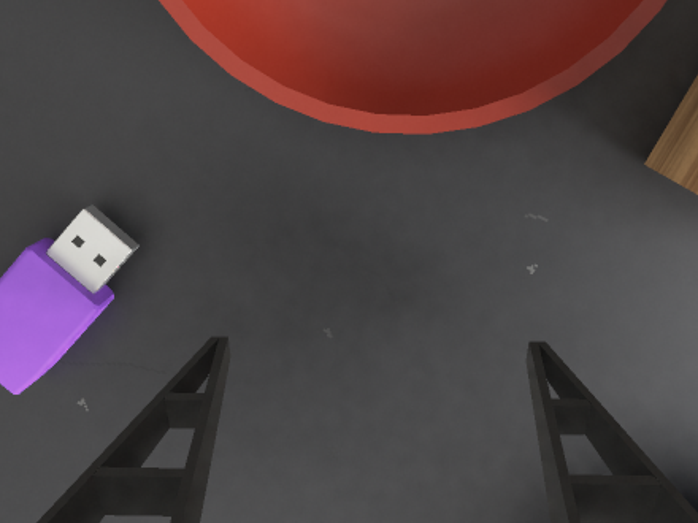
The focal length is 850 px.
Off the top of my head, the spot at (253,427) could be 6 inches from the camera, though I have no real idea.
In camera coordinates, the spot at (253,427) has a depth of 7 inches.
